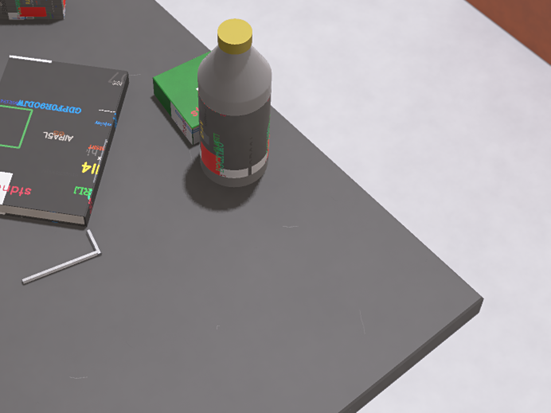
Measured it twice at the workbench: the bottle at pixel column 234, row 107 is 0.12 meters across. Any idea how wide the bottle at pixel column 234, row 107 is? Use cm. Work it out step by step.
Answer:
Physical size ≈ 12.0 cm, as given
There's nothing to calculate: the width is 12.0 cm.
